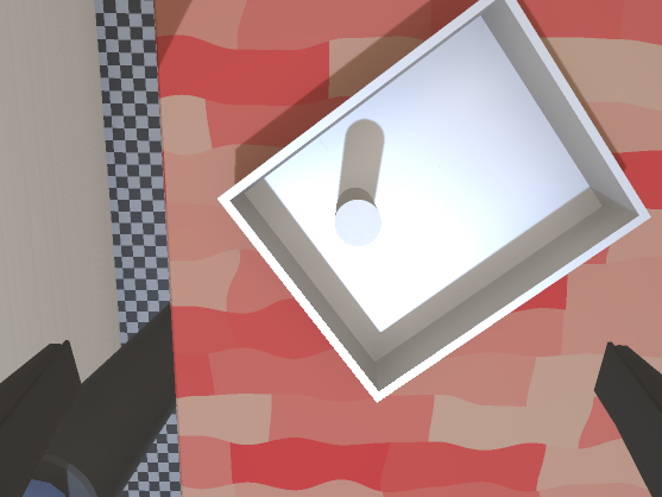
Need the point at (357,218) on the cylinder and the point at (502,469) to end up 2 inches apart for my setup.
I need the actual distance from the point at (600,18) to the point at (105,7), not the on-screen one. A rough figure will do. Roughly 35 inches.
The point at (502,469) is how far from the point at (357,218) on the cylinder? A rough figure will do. Roughly 10 inches.
